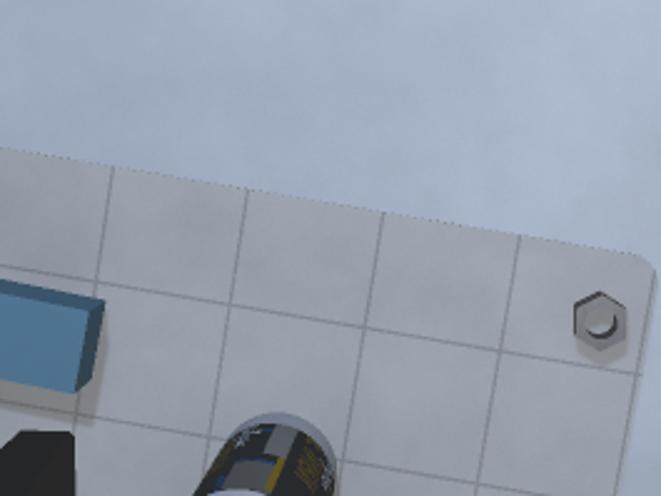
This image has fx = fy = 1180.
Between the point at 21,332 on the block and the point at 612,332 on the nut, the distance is 22.7 centimetres.
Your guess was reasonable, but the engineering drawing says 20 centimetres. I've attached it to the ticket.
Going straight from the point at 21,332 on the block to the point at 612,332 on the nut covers 20 centimetres.
